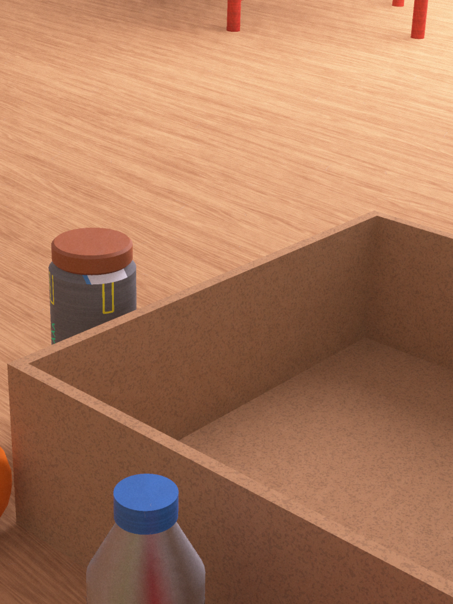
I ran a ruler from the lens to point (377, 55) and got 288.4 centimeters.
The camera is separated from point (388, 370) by 128.9 centimeters.
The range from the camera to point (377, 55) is 288.4 centimeters.
